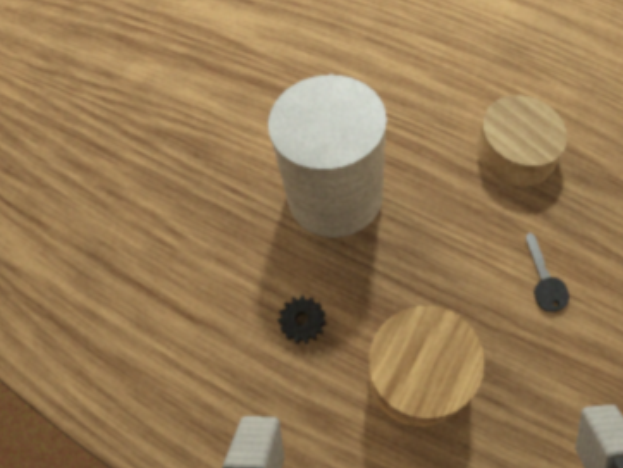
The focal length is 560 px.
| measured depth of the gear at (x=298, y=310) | 12.4 inches |
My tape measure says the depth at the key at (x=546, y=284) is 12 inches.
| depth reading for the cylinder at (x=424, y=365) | 10.2 inches |
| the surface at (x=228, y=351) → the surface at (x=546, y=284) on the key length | 7.4 inches |
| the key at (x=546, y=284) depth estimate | 12 inches |
